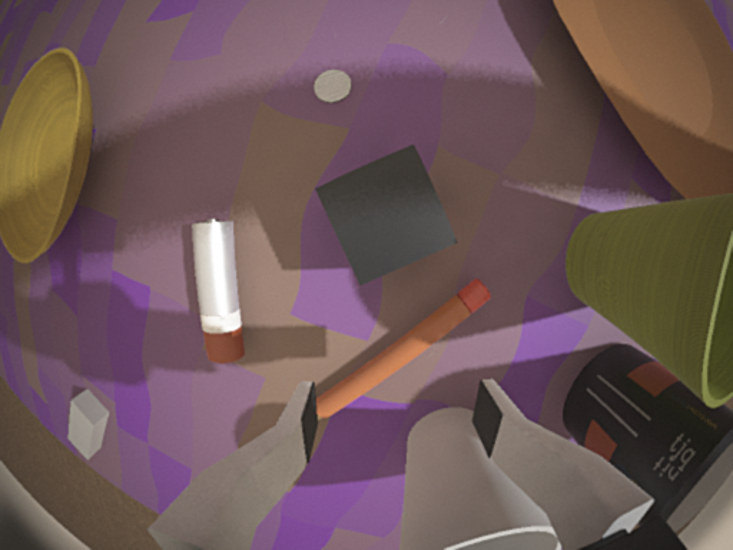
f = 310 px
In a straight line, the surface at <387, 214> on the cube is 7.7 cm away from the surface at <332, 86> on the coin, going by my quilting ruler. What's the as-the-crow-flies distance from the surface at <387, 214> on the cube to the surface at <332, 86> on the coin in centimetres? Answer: 7.7
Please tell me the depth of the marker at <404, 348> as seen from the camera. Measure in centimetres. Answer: 14.2
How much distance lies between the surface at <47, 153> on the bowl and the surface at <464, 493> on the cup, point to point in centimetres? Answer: 33.6
